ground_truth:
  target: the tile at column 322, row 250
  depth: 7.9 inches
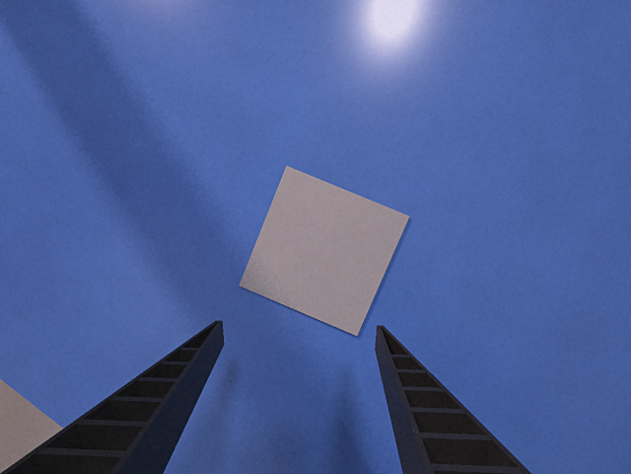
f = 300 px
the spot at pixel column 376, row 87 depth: 7.6 inches
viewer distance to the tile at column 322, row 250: 7.9 inches
